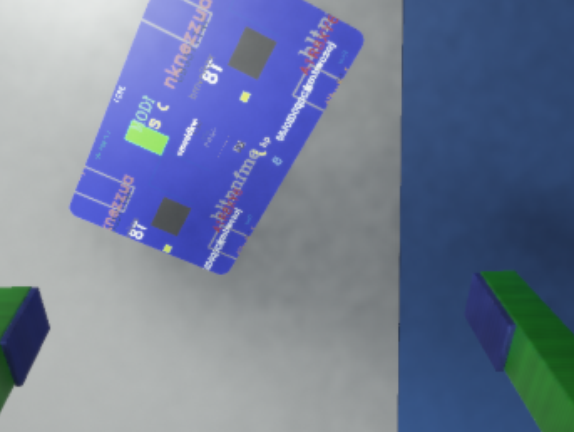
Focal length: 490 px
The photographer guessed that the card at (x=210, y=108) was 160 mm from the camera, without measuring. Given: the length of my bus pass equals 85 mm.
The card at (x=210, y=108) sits 132 mm from the camera.
